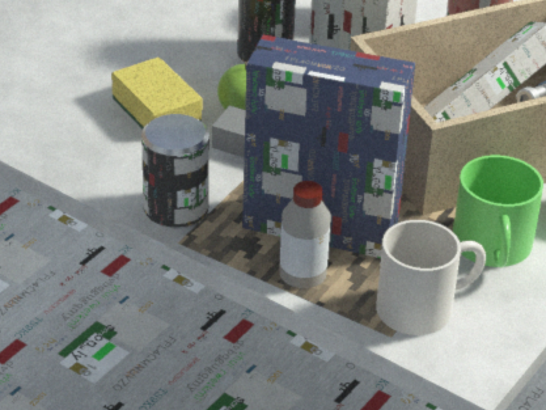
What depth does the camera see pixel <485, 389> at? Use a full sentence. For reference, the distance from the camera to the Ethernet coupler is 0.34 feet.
Seen from the camera, pixel <485, 389> lies at a depth of 4.9 feet.
